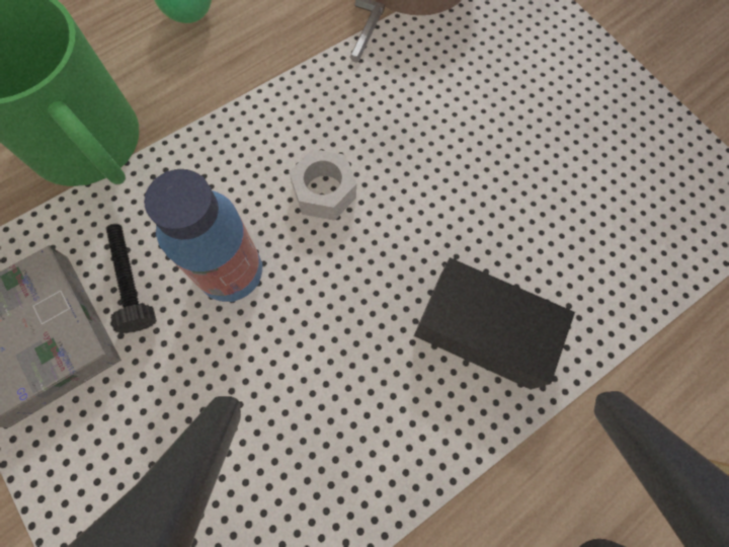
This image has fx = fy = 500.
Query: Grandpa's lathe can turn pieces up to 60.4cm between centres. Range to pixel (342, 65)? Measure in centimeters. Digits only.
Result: 37.5
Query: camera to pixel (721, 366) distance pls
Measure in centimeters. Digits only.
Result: 31.2
